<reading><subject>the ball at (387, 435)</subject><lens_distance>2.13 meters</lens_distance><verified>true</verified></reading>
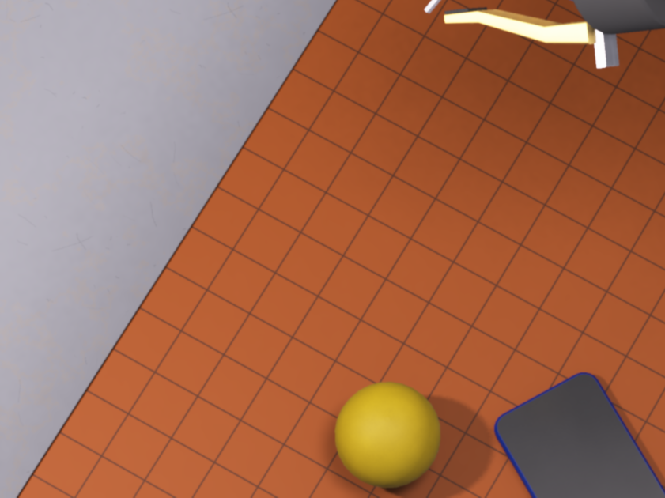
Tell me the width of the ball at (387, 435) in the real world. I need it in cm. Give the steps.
Distance ≈ 213.0 cm (from the question)
Opposite edges: (335, 434), (440, 434)
Span in the image = 440 - 335 = 105 px
Focal length ≈ 3410 px
True span = distance * span in the image / focal length = 213.0 * 105 / 3410 = 6.6 cm
